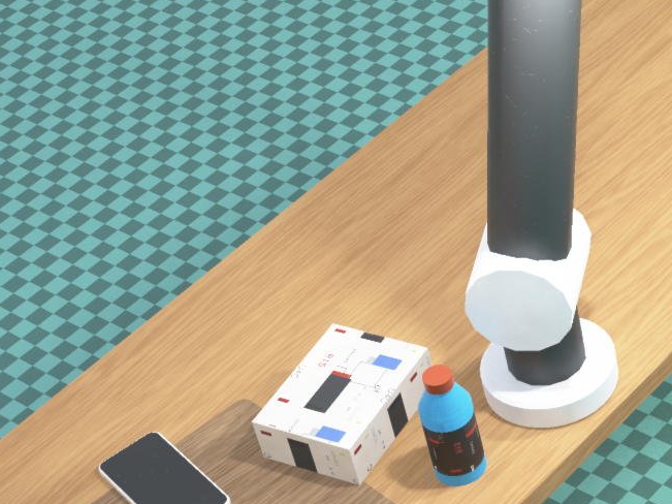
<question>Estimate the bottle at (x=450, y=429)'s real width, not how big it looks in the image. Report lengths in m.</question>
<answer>The physical width of the bottle at (x=450, y=429) comes out to 0.05m.</answer>
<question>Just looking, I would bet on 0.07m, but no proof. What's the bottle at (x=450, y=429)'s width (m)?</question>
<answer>The bottle at (x=450, y=429) measures 0.05m across.</answer>
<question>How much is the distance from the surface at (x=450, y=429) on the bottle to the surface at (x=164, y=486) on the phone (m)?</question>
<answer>The direct distance between the surface at (x=450, y=429) on the bottle and the surface at (x=164, y=486) on the phone works out to 0.33m.</answer>
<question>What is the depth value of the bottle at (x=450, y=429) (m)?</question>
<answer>Measured from the camera, the bottle at (x=450, y=429) is 2.04m away.</answer>
